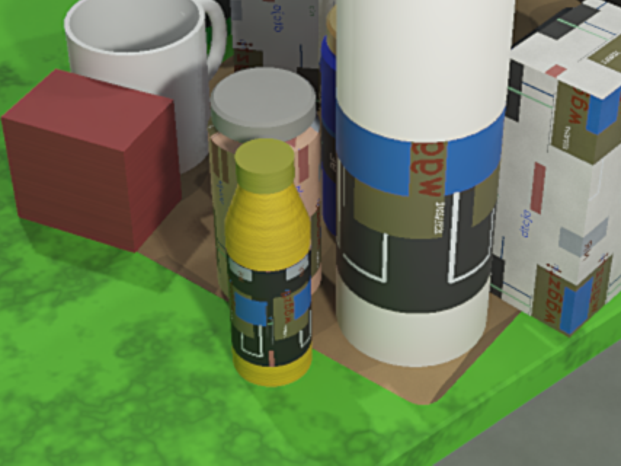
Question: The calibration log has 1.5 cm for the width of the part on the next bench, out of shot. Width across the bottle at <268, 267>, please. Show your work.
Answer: Distance ≈ 69.3 cm
Edges: (228, 264), (310, 259)
Span in the image = √((310 - 228)² + (264 - 259)²) = 82 px
Focal length ≈ 1330 px
Actual span = distance × span in the image / focal length = 69.3 × 82 / 1330 = 4.3 cm
